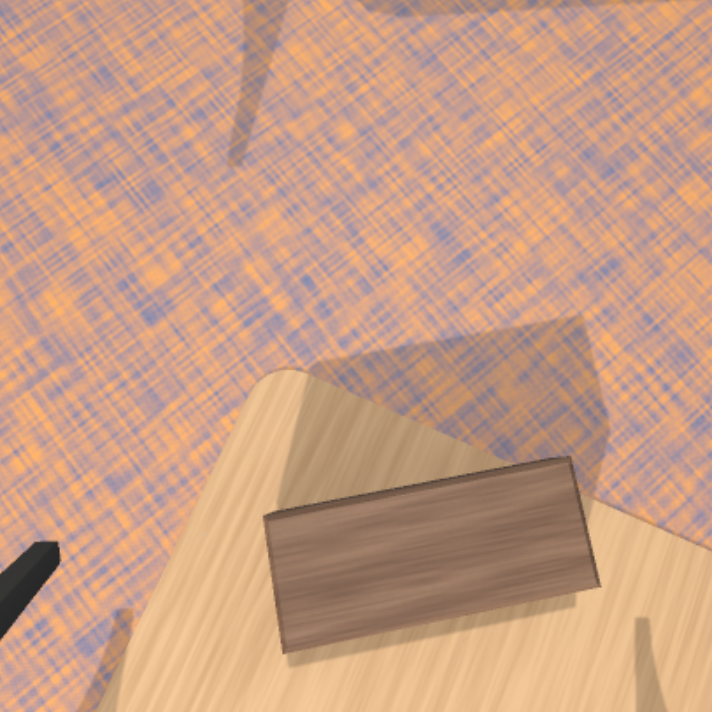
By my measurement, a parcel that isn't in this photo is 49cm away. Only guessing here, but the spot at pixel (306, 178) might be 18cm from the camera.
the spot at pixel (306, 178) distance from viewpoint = 17cm
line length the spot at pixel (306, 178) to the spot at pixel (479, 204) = 4cm
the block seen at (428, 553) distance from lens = 13cm
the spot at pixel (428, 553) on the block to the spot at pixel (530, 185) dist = 9cm
